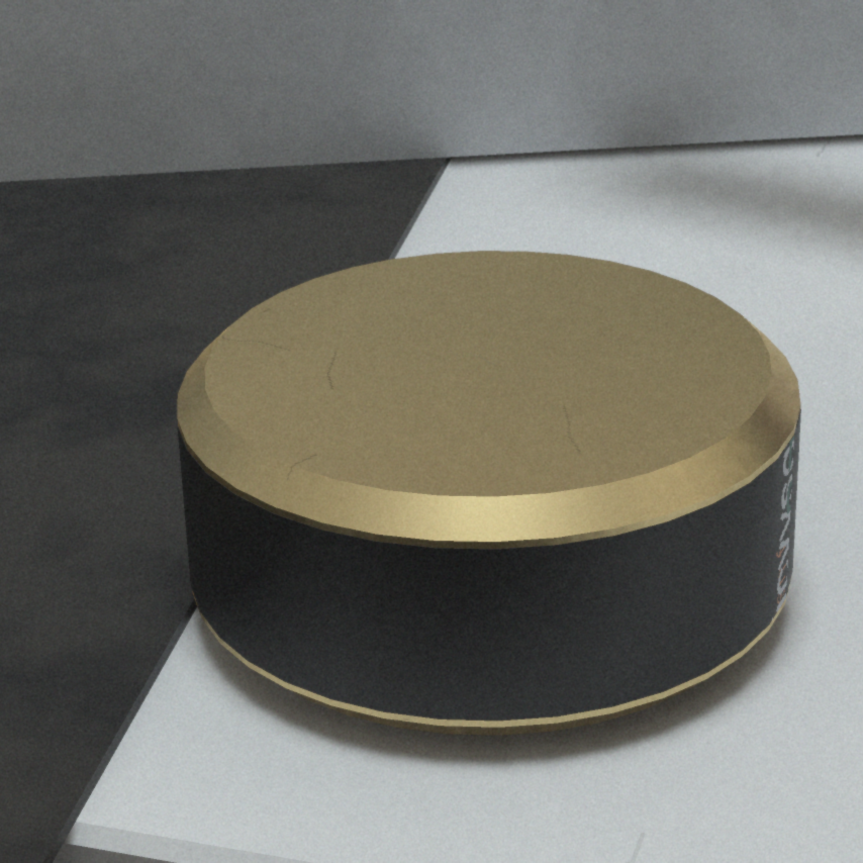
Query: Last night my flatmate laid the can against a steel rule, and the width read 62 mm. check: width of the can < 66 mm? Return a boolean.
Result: True
